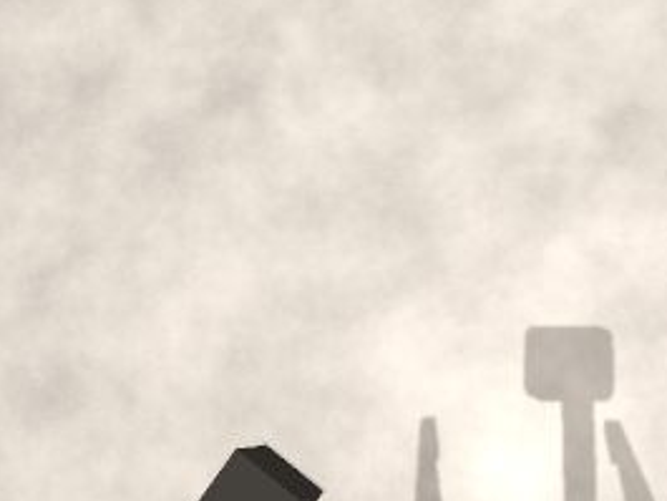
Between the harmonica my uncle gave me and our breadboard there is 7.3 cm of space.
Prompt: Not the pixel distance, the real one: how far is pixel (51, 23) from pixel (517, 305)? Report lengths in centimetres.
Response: ~34.8 cm

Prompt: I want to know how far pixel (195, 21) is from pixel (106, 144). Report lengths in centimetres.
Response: ~9.4 cm

